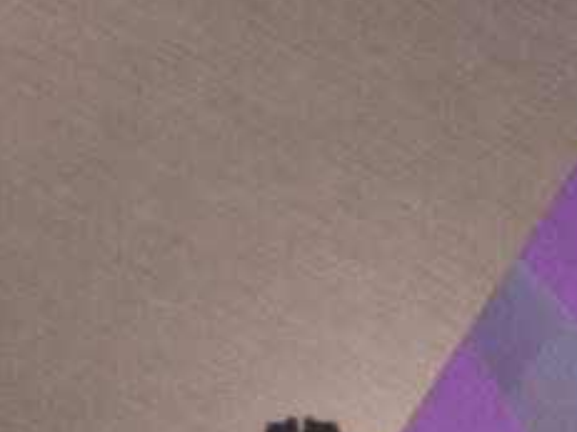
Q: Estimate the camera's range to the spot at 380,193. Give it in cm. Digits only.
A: 25.6
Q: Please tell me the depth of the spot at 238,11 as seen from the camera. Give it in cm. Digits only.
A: 23.7
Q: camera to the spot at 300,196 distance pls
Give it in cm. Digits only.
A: 25.5
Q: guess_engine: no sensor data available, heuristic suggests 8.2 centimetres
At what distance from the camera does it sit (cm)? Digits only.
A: 25.5
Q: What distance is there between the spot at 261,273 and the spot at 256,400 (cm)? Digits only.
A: 4.8
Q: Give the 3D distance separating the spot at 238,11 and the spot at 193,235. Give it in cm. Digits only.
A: 7.1
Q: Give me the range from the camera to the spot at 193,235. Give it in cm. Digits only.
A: 25.7
